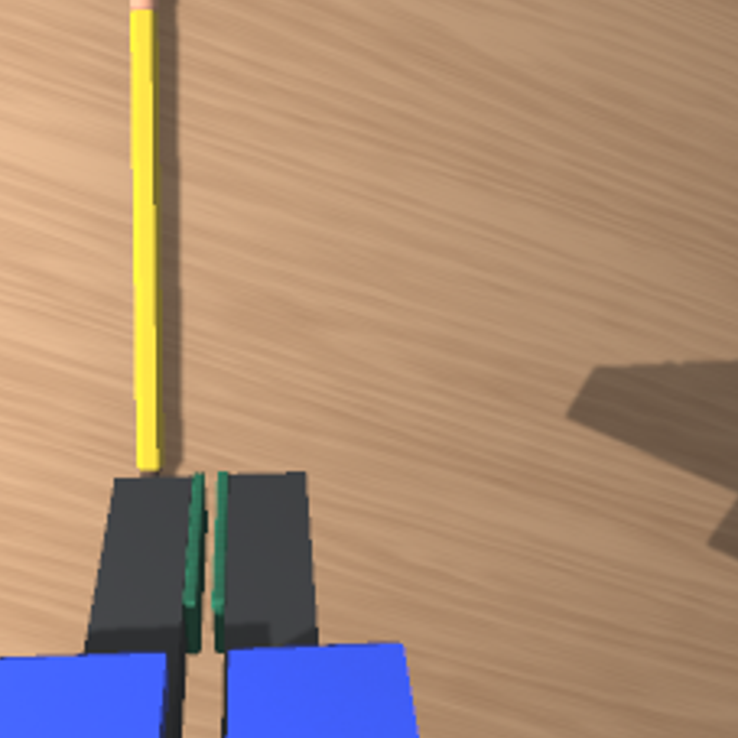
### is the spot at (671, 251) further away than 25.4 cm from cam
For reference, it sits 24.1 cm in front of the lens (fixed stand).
no

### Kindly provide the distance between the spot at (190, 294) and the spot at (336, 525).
6.9 cm

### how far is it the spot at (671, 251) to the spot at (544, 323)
3.9 cm

